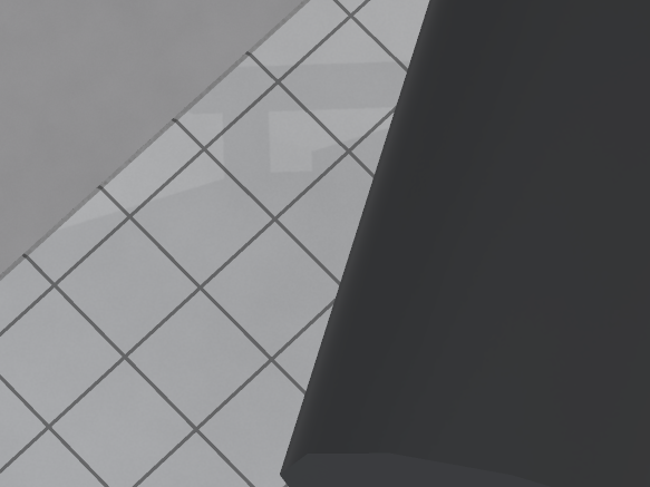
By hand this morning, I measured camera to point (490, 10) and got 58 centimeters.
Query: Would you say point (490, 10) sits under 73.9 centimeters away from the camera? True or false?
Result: true
